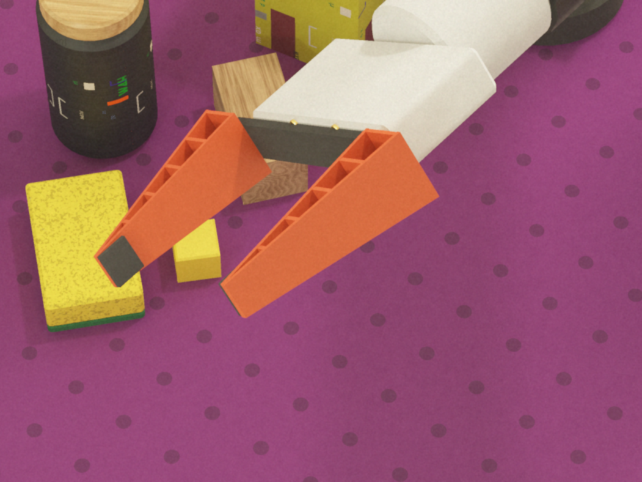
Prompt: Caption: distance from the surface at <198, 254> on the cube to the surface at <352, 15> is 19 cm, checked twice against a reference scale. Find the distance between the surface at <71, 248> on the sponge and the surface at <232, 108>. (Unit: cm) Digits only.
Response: 14

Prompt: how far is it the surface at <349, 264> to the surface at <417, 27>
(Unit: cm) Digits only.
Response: 46

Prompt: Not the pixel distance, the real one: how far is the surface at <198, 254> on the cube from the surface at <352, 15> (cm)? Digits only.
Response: 19

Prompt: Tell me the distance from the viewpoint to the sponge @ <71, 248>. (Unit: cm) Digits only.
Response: 175

